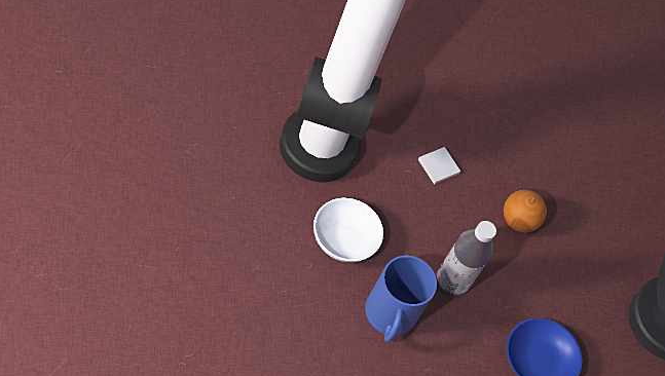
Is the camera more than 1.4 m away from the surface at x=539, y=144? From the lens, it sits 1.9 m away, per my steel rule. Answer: yes
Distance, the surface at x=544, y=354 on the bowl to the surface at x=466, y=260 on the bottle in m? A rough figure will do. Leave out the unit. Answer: 0.2
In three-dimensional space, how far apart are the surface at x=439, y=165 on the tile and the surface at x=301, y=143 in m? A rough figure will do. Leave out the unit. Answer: 0.2
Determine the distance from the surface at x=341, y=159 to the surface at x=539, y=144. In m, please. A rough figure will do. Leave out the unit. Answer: 0.3
